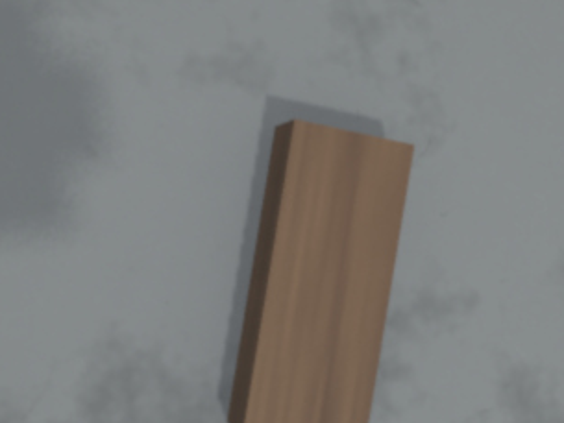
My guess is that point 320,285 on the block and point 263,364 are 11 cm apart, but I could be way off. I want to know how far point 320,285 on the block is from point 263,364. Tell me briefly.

Taking depth into account, point 320,285 on the block and point 263,364 are 2.2 cm apart.

